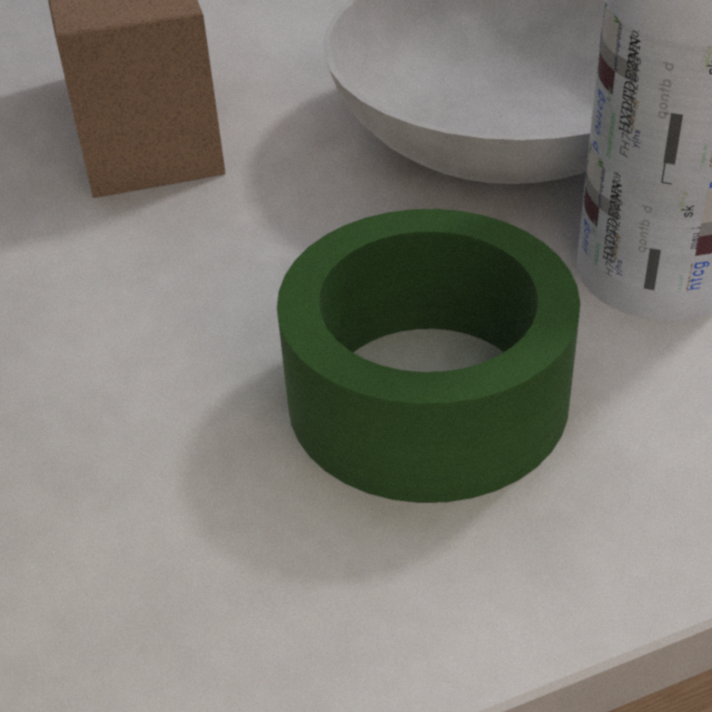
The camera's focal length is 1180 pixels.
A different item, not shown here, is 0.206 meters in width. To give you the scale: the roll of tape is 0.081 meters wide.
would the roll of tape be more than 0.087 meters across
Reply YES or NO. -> NO.
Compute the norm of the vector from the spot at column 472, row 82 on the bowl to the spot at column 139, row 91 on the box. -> 0.145 meters.
